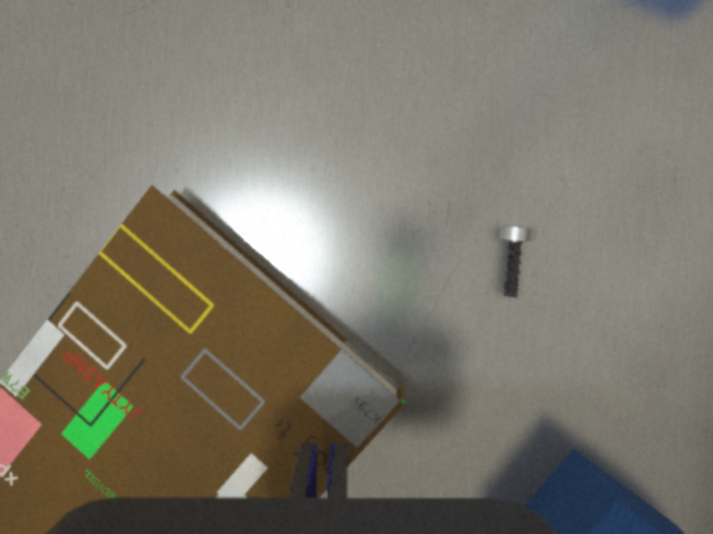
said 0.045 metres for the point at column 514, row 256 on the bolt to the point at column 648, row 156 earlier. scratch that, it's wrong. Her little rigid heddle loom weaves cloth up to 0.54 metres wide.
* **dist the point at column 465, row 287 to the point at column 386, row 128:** 0.068 metres.
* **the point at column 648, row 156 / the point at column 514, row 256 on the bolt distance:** 0.061 metres.
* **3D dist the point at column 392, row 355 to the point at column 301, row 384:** 0.038 metres.
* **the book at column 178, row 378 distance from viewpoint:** 0.172 metres.
